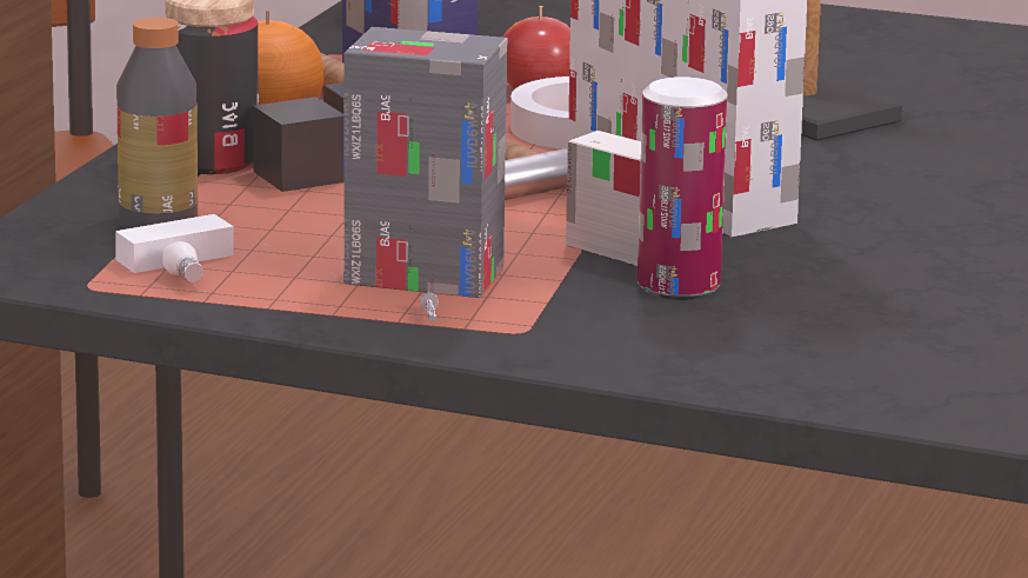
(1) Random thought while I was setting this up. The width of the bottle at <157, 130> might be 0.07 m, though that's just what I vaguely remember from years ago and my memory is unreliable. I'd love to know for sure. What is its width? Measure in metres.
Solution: 0.05
